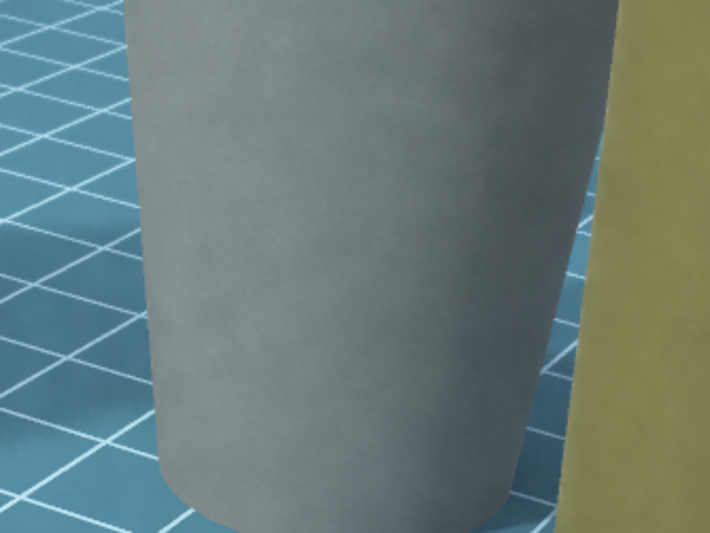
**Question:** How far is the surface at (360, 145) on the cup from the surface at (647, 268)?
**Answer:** Approx. 6.9 centimetres

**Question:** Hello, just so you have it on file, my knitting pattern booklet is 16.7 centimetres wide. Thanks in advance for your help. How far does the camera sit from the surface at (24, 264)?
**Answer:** Approx. 44.7 centimetres

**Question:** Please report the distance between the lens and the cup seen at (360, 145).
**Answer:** Approx. 32 centimetres

